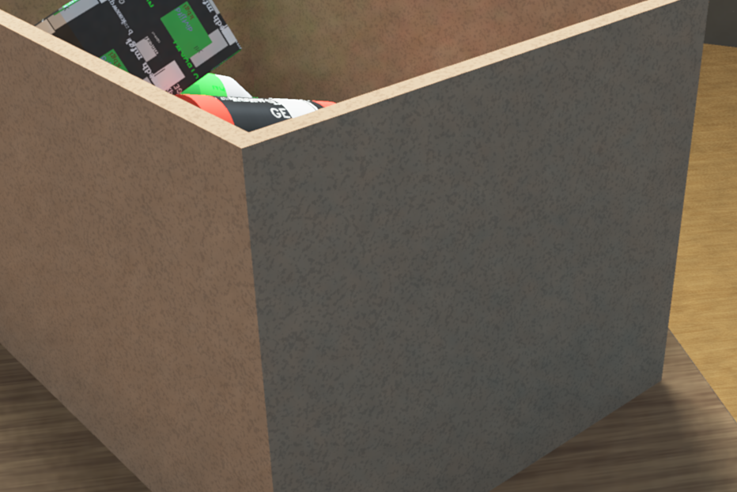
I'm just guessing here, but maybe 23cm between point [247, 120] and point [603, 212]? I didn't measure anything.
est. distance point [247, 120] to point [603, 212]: 18cm
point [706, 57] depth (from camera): 342cm
